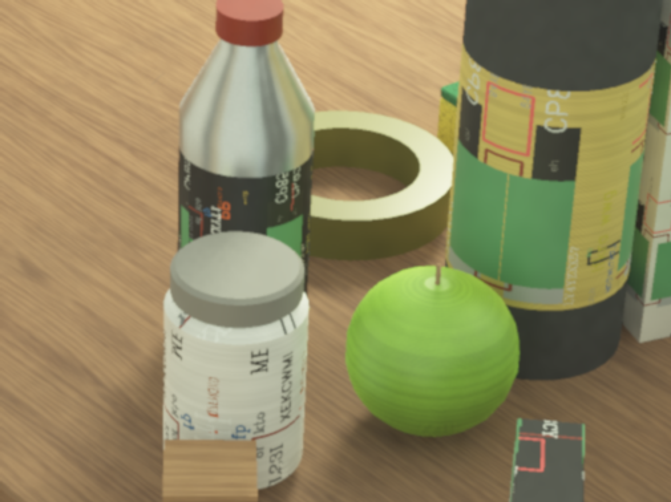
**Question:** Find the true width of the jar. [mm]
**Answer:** 61 mm

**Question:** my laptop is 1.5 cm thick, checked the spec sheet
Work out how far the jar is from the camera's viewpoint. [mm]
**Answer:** 1047 mm

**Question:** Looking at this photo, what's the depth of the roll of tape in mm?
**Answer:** 1255 mm

